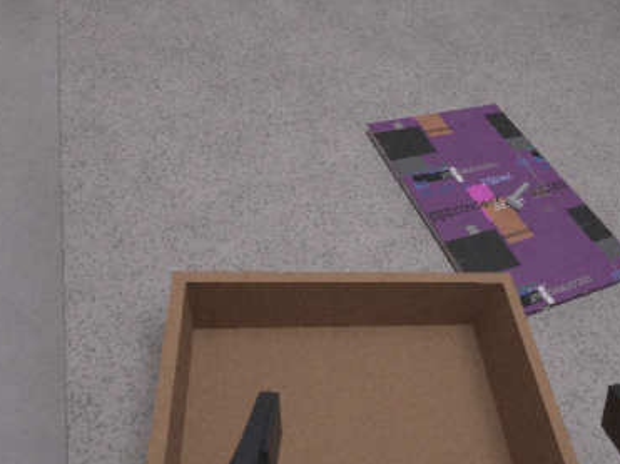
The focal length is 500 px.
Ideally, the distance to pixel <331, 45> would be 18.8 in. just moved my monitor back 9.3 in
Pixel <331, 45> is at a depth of 23.5 in.
